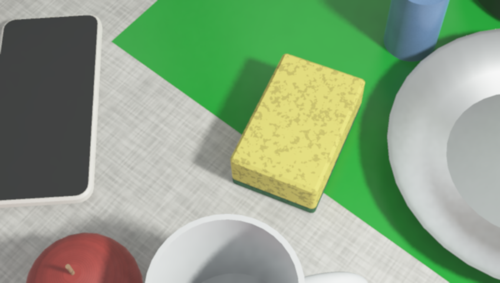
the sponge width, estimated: 61 millimeters
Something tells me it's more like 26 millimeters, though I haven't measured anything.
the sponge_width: 61 millimeters
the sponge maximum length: 93 millimeters
